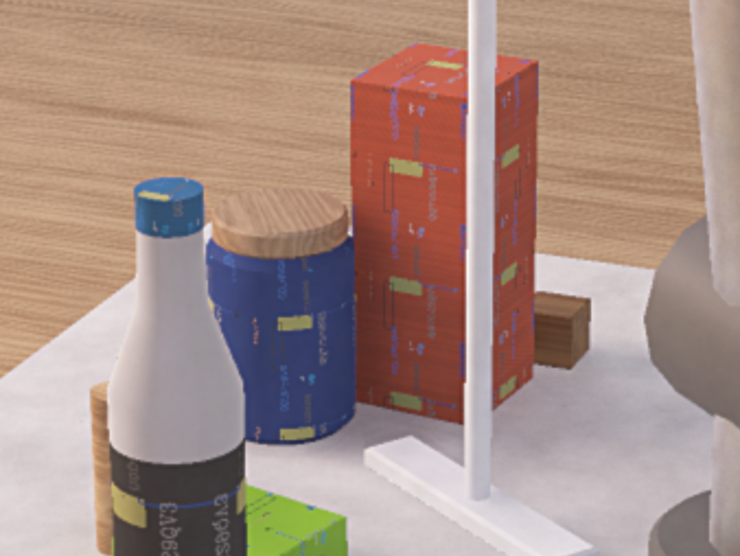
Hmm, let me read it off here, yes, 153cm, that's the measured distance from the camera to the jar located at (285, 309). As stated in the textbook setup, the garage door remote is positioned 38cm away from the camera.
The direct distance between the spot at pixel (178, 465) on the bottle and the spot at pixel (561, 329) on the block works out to 43cm.
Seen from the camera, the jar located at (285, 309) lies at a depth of 153cm.
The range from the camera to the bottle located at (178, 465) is 127cm.
